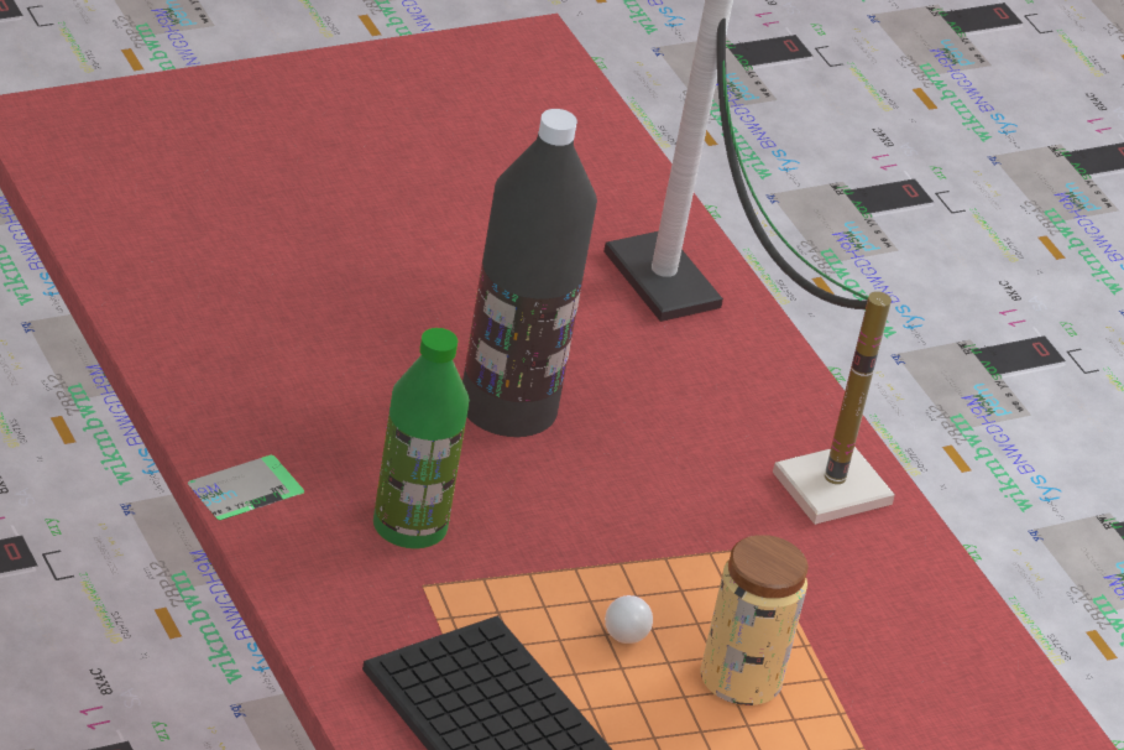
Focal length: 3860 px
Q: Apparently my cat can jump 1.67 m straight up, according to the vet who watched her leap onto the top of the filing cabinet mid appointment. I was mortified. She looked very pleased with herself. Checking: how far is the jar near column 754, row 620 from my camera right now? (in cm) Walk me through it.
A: True size ≈ 14.4 cm
Opposite edges: (733, 703), (775, 537)
Size in pixels = √((775 - 733)² + (703 - 537)²) = 171 px
Distance from the camera = focal length × true size / size in pixels = 3860 × 14.4 / 171 = 325.1 cm
